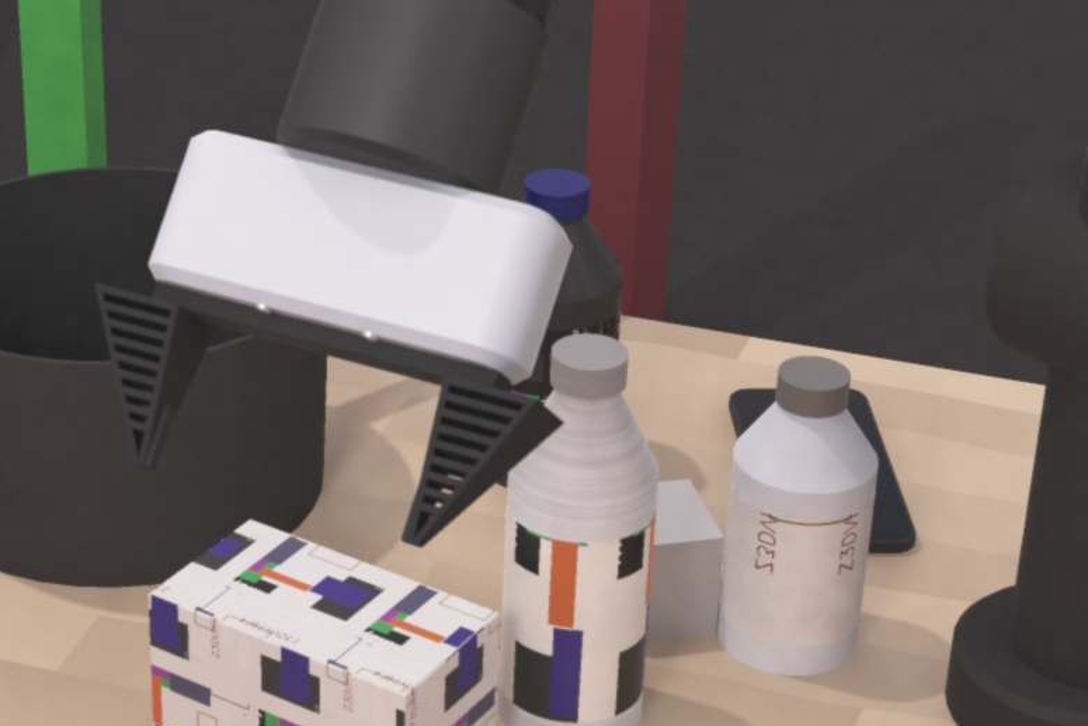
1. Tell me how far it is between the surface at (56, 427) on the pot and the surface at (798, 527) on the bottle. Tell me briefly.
Around 319 millimetres, point to point.
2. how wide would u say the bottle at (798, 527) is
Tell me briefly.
I'd put it at 60 millimetres.
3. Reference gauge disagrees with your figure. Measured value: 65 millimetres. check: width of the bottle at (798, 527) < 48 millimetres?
No
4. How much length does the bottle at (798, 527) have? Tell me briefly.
It's 151 millimetres long.
